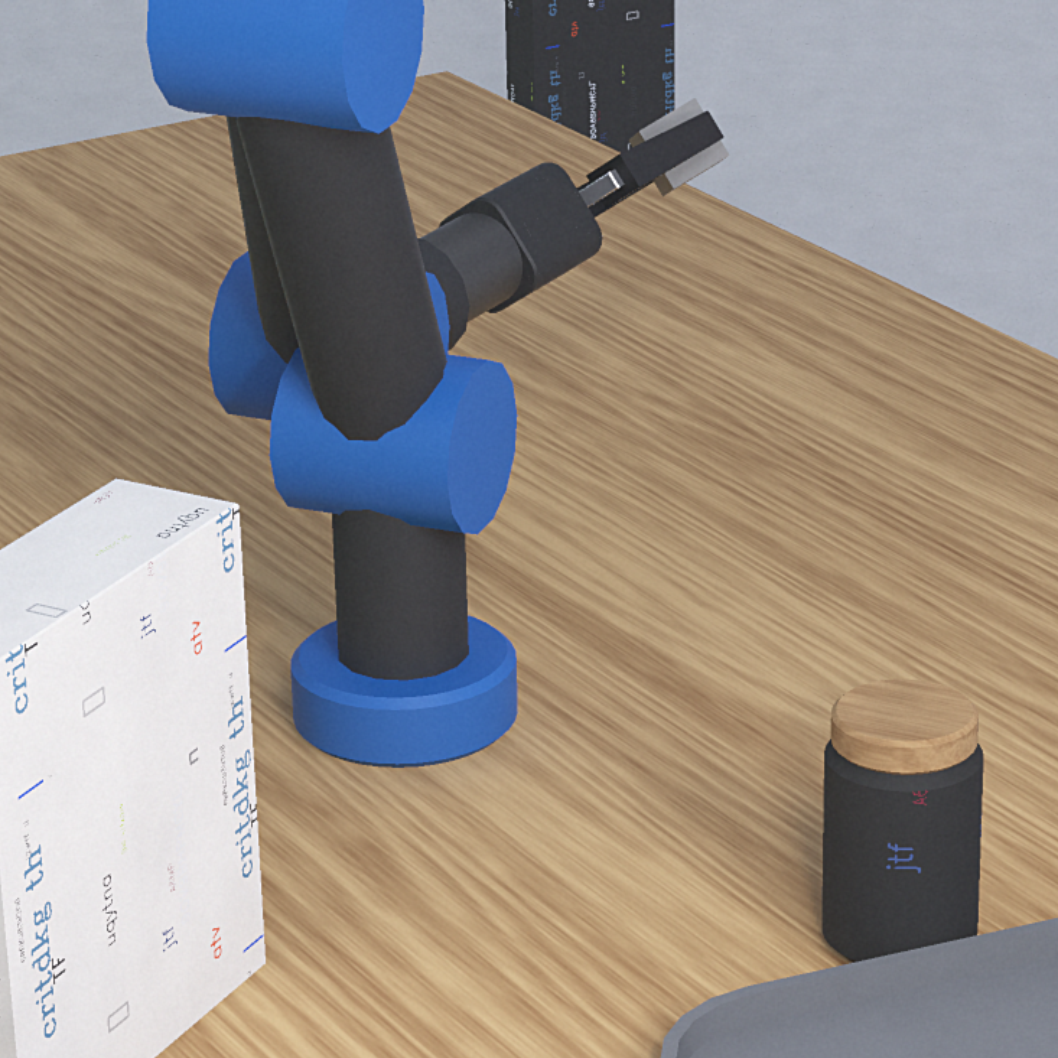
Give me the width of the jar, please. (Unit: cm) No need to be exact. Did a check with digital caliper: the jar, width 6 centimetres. 6 centimetres
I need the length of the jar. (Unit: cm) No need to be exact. roughly 10 centimetres
